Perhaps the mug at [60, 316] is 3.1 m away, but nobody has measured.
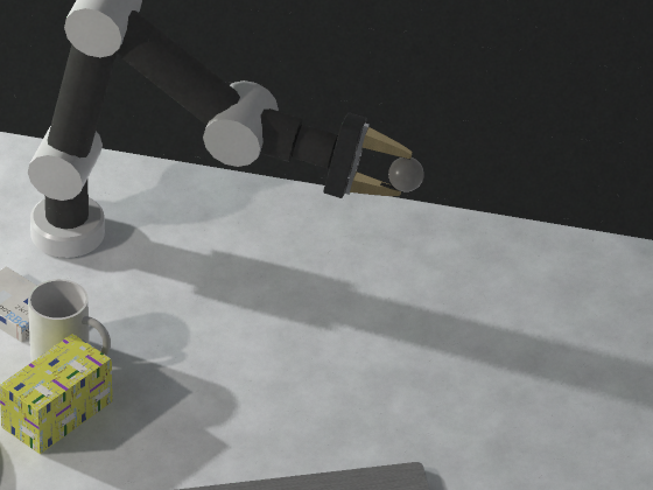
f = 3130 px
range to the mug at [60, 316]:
3.9 m
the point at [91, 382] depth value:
3.7 m
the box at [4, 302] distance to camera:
3.9 m
